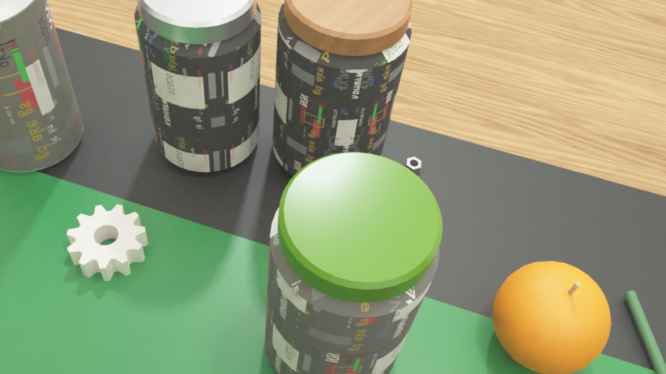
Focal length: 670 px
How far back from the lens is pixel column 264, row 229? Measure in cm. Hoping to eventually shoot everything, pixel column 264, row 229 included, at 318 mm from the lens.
Approximately 41.6 centimetres
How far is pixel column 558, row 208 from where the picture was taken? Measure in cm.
Approximately 44.9 centimetres
